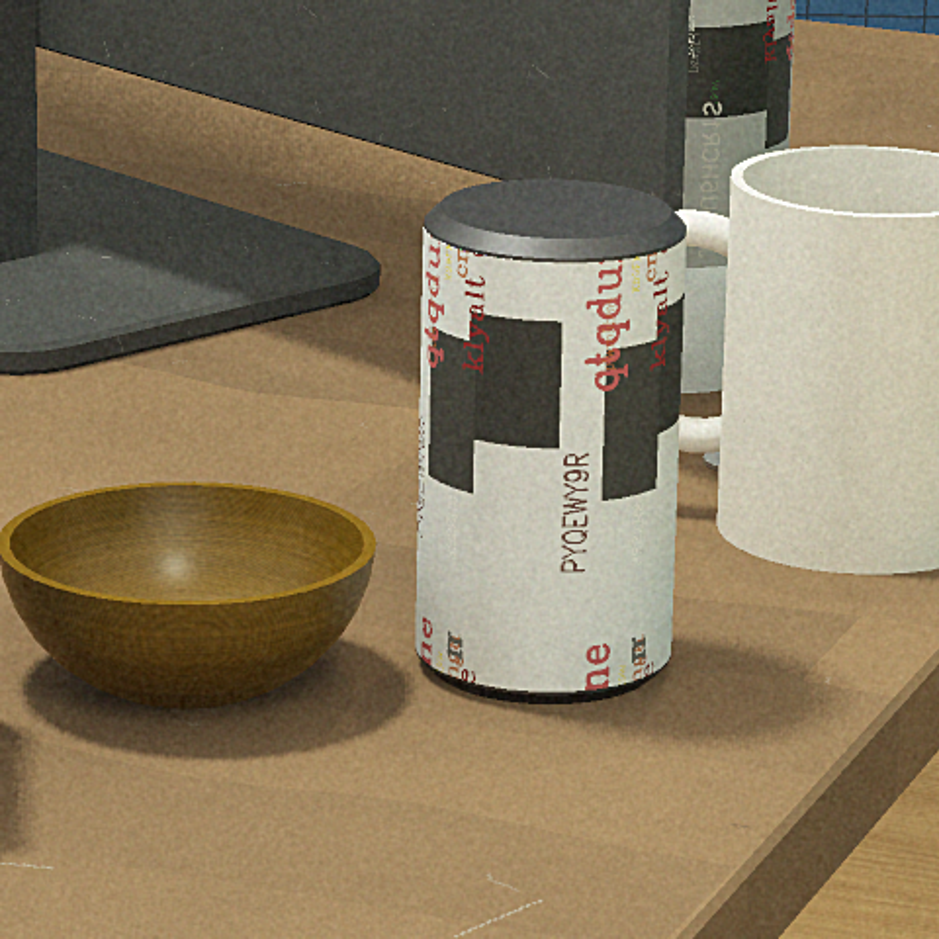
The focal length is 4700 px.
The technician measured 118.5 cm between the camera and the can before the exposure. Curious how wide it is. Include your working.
Depth ≈ 118.5 cm (given)
Opposite edges: (419, 438), (677, 444)
Apparent size = √((677 - 419)² + (444 - 438)²) = 258 px
Physical size = depth · apparent size / focal length = 118.5 · 258 / 4700 = 6.5 cm
